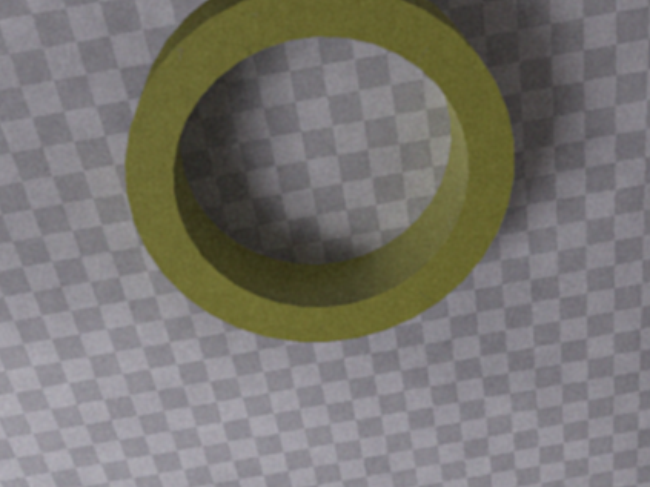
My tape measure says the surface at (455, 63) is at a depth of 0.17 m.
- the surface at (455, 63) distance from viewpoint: 0.17 m
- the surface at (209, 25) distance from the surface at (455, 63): 0.048 m
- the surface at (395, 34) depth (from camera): 0.166 m
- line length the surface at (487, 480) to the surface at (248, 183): 0.116 m
